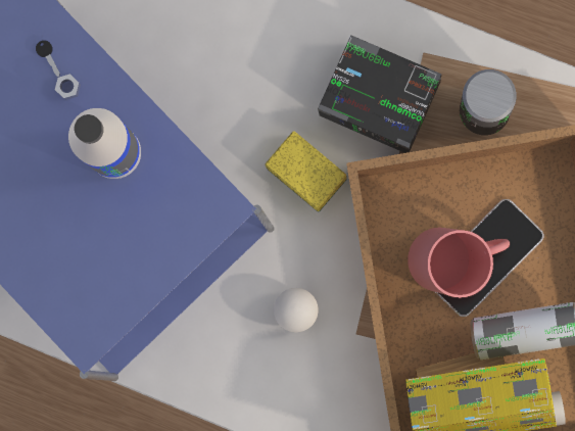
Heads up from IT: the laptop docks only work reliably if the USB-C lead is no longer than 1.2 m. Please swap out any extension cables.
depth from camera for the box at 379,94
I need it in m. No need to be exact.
2.4
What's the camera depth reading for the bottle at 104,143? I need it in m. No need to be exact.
2
